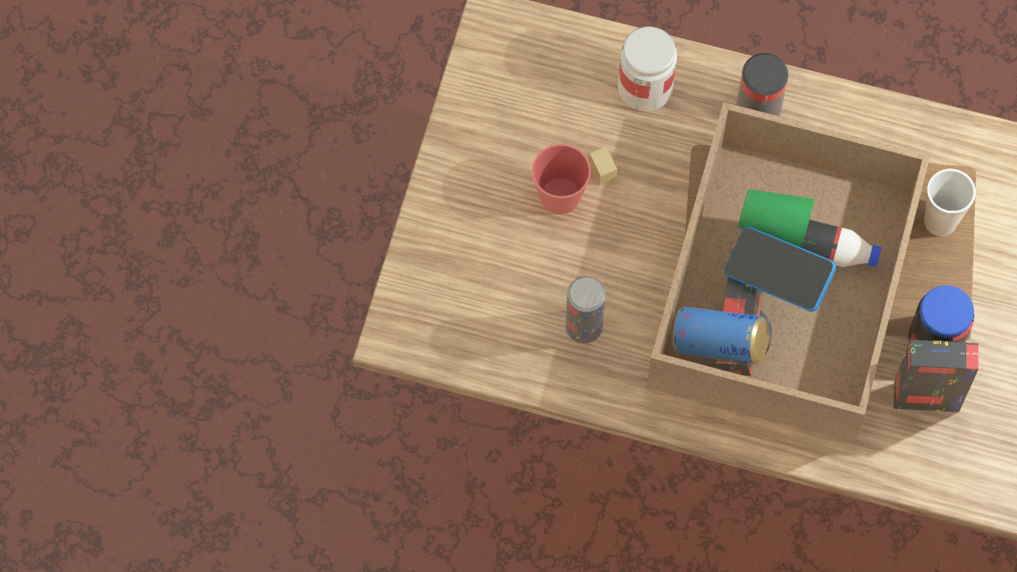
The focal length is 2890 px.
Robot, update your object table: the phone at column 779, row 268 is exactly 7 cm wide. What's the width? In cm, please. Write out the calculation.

Real size ≈ 7.0 cm, as given
There's nothing to calculate: the width is 7.0 cm.
